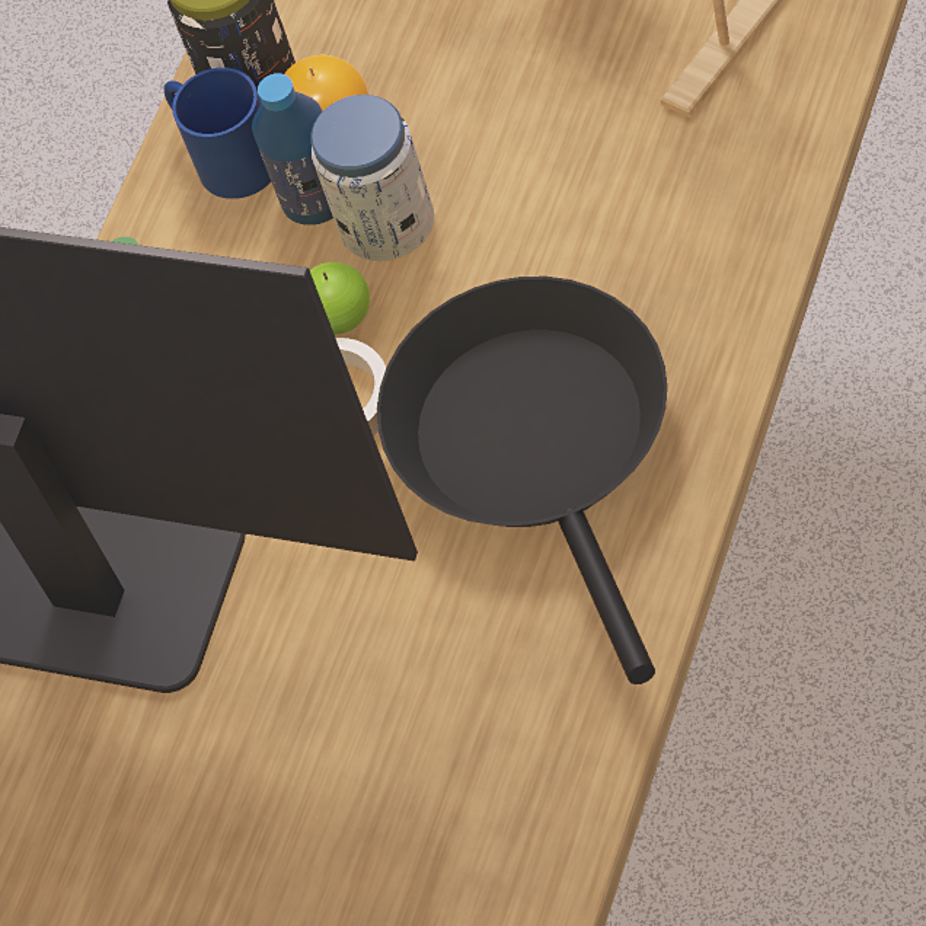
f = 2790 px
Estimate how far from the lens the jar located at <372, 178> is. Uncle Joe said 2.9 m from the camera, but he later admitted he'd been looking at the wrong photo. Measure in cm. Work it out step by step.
Physical span ≈ 8.2 cm
Edges: (325, 193), (418, 162)
Span in the image = √((418 − 325)² + (193 − 162)²) = 98 px
Depth = focal length × physical span ÷ span in the image = 2790 × 8.2 ÷ 98 = 233.4 cm
